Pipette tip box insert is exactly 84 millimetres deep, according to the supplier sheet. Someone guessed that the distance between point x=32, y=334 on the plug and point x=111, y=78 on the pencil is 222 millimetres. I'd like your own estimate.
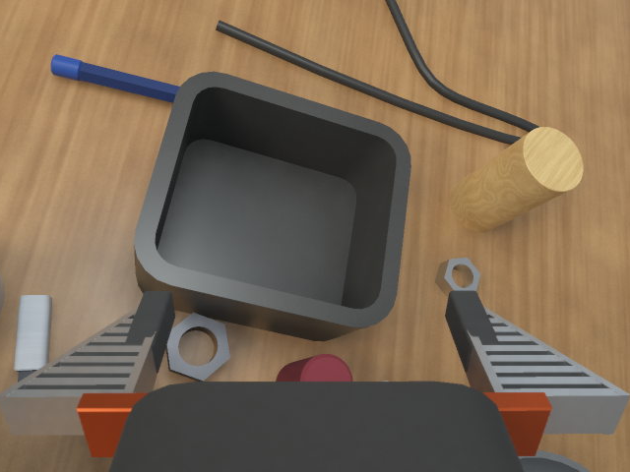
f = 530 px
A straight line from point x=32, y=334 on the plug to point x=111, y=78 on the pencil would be 126 millimetres long.
